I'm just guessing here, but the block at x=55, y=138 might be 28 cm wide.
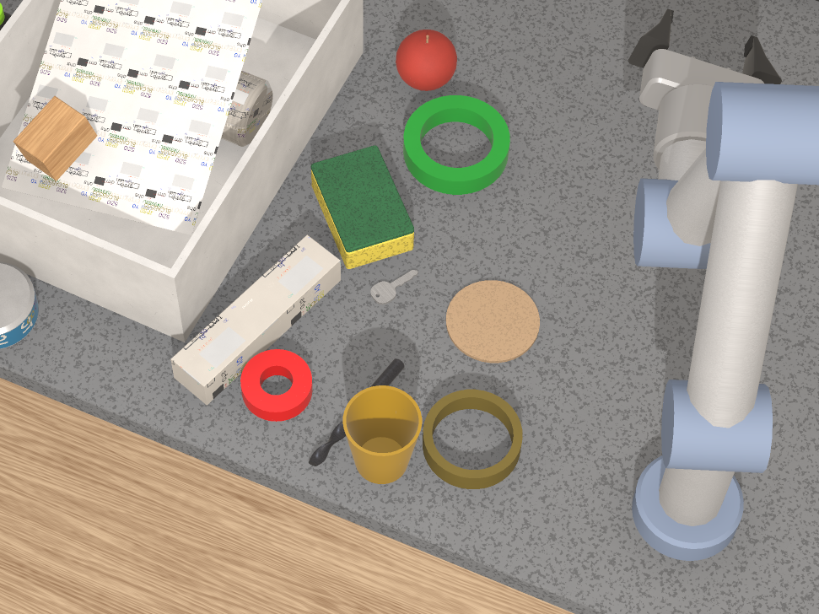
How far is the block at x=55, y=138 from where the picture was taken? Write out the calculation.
Physical size ≈ 6.7 cm
Endpoints: (32, 163), (78, 112)
Size in pixels = sqrt((78 - 32)^2 + (163 - 112)^2) = 69 px
Focal length ≈ 1850 px
Distance = focal length * physical size / size in pixels = 1850 * 6.7 / 69 = 179.6 cm
